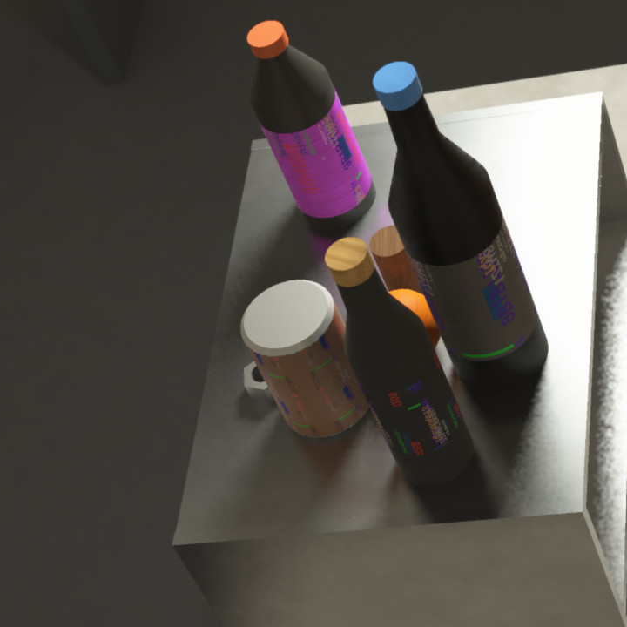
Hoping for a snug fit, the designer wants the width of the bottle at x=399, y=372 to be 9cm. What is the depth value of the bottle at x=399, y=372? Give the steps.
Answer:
Actual span ≈ 5.8 cm
Edges: (356, 378), (431, 343)
Span in pixels = √((431 - 356)² + (378 - 343)²) = 83 px
Focal length ≈ 2050 px
Depth = focal length · actual span / span in pixels = 2050 · 5.8 / 83 = 143.3 cm
